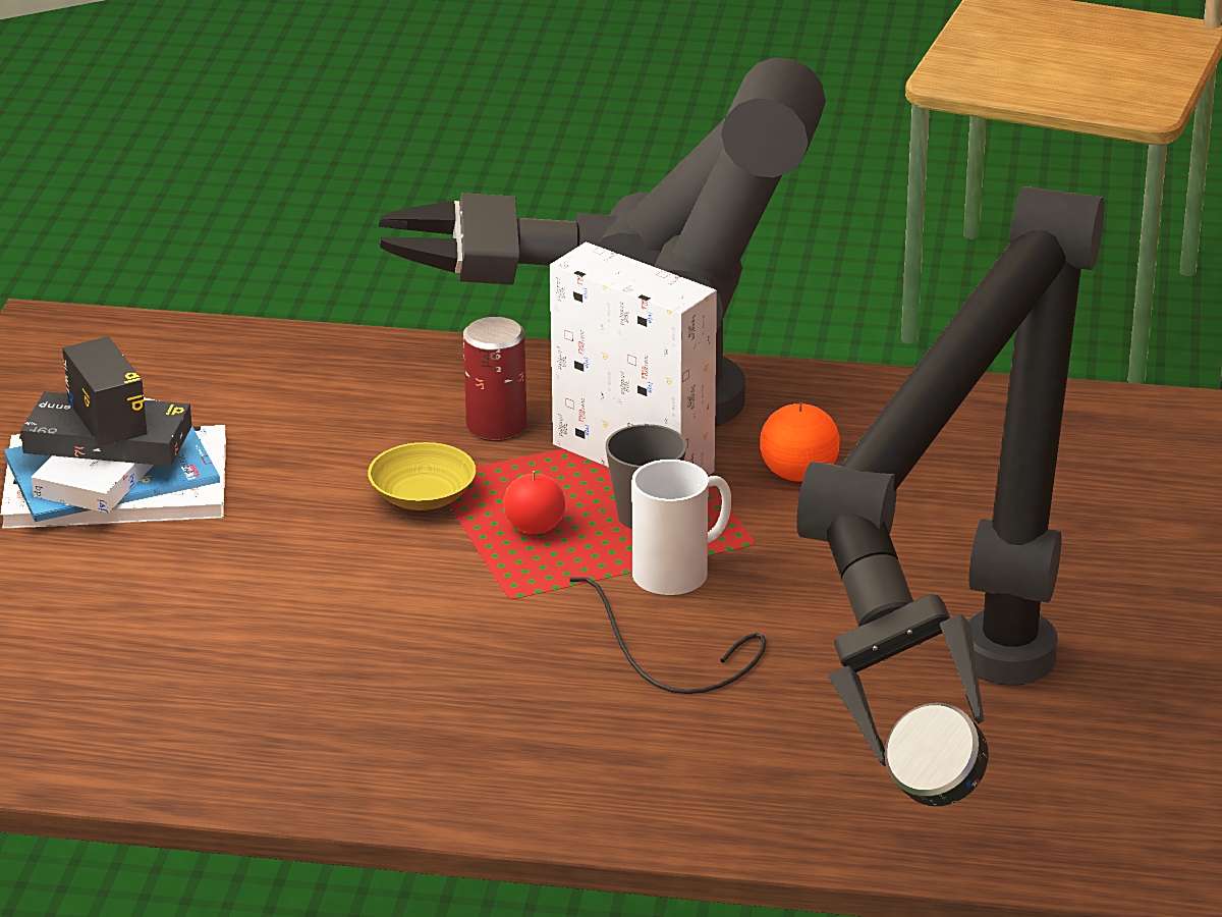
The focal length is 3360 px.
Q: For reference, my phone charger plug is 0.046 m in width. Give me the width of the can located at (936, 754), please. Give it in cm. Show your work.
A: Depth ≈ 287.7 cm
Edge pixels: (900, 718), (972, 790)
Apparent size = √((972 - 900)² + (790 - 718)²) = 102 px
Real size = depth × apparent size / focal length = 287.7 × 102 / 3360 = 8.7 cm
